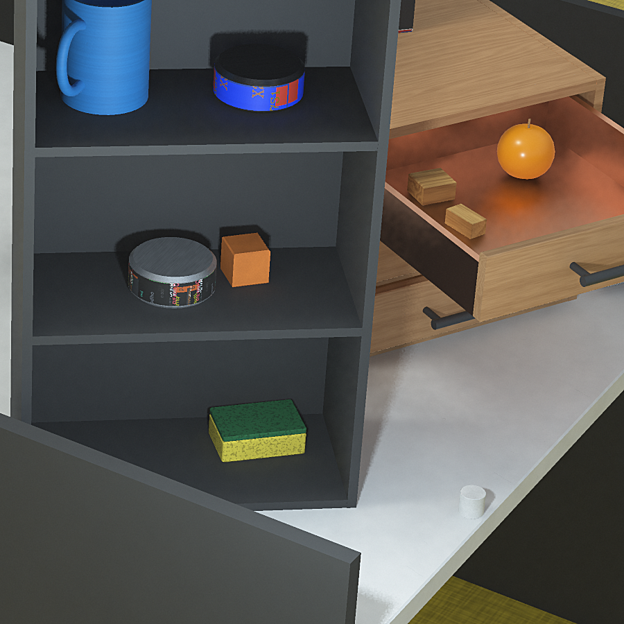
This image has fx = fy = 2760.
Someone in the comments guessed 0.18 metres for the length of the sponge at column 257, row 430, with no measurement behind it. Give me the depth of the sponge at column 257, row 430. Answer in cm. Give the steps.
True span ≈ 9.5 cm
Edges: (210, 435), (304, 425)
Span in pixels = √((304 − 210)² + (435 − 425)²) = 95 px
Distance from the camera = focal length × true span / span in pixels = 2760 × 9.5 / 95 = 276.0 cm
